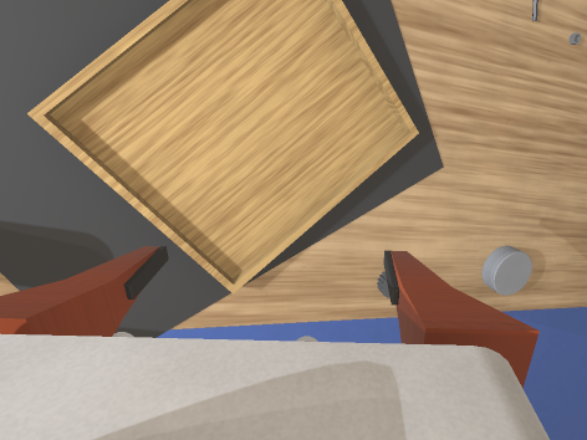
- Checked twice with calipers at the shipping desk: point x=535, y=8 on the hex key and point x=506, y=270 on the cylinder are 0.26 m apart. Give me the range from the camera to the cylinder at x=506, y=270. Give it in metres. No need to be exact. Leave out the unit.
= 0.38
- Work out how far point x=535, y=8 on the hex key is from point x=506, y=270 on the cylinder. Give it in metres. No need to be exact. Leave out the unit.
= 0.26
